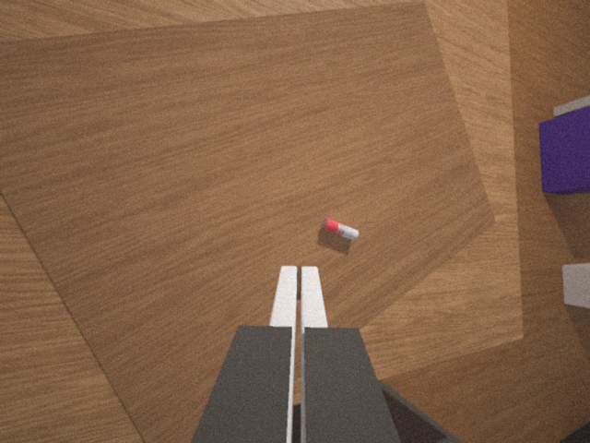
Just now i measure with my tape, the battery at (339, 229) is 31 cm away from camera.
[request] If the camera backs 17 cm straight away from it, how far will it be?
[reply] 48 cm
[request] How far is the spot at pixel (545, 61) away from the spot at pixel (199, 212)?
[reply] 282.4 cm
